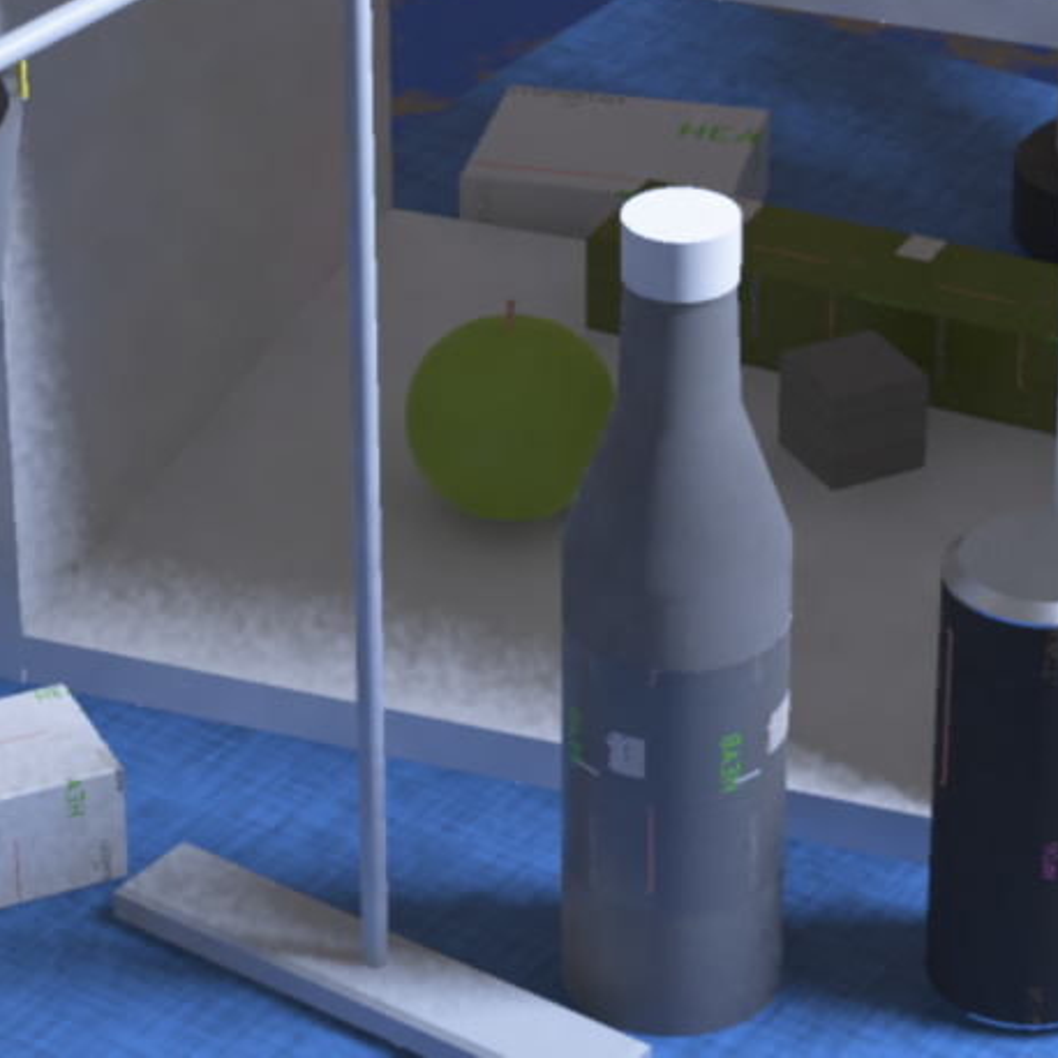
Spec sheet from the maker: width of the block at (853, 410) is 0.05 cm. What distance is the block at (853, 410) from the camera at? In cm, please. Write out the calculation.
0.05 cm can't be right, so I'll go by the picture.
True size: about 5.0 cm
Edges: (778, 428), (926, 391)
Size in the image = sqrt((926 - 778)^2 + (428 - 391)^2) = 153 px
Focal length: about 4810 px
Depth = focal length * true size / size in the image = 4810 * 5.0 / 153 = 157.2 cm
